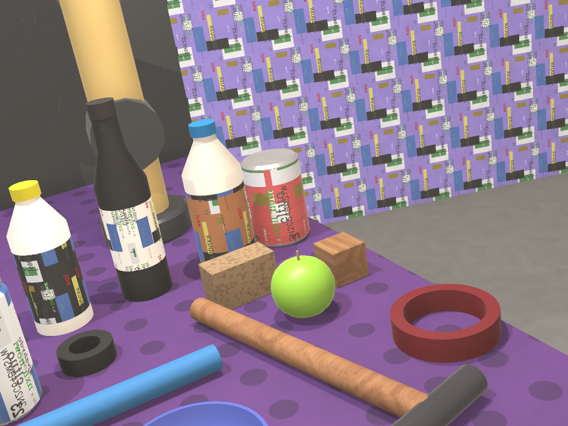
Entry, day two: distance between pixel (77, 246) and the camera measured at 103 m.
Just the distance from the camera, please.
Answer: About 103cm, going by the photo. Is 103 m a typo?
